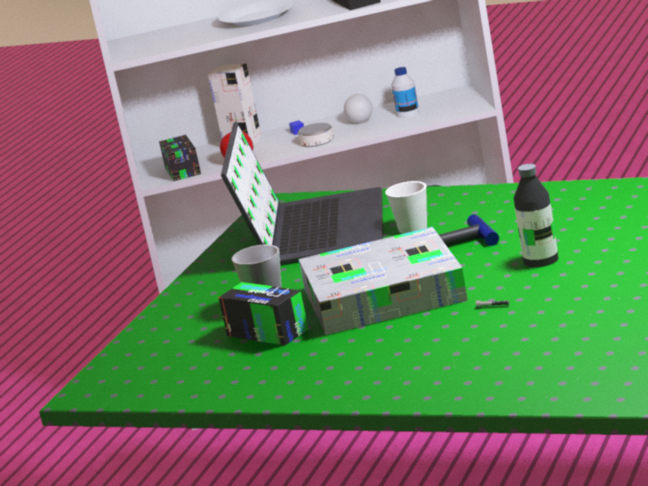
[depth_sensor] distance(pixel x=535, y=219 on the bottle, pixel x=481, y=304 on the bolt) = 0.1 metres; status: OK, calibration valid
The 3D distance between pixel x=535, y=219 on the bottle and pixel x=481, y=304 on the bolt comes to 0.1 metres.
